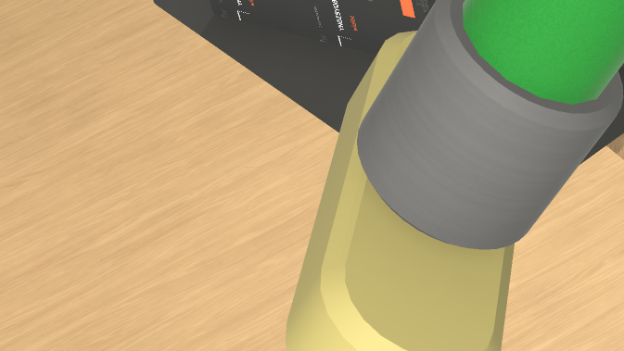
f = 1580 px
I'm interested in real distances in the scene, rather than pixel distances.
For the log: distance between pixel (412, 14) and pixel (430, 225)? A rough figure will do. 46 centimeters
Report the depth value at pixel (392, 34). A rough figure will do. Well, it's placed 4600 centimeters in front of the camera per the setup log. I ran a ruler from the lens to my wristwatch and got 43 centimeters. That 4600 centimeters doesn't fit this picture. I'd estimate 88 centimeters.
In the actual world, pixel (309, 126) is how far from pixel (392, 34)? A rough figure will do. 113 centimeters
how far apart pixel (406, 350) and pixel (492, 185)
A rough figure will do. 5 centimeters
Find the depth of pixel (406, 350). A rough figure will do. 39 centimeters
